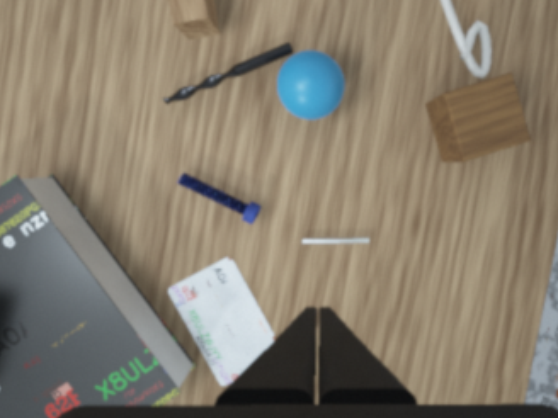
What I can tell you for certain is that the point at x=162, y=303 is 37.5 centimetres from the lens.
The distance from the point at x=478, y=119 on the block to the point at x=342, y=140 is 11.5 centimetres.
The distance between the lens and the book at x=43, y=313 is 34.1 centimetres.
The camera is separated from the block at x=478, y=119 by 27.6 centimetres.
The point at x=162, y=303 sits 37.5 centimetres from the camera.
